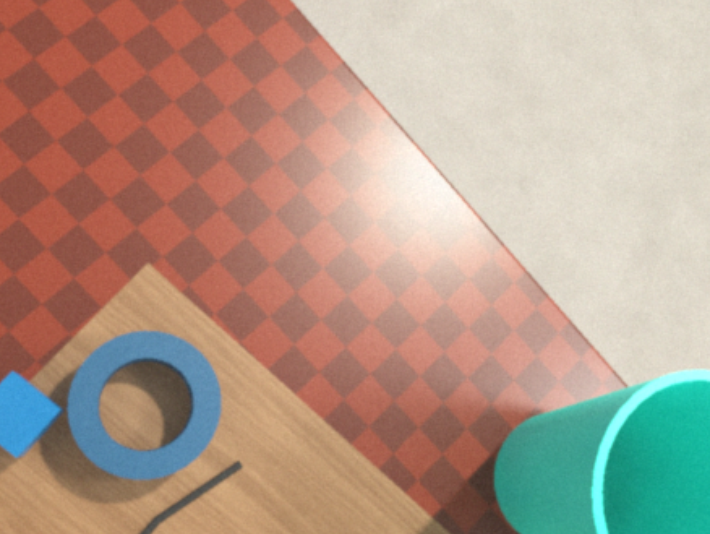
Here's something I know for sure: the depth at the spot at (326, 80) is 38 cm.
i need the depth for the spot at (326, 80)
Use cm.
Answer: 38 cm
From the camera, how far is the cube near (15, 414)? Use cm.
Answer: 31 cm
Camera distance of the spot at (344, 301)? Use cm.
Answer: 37 cm
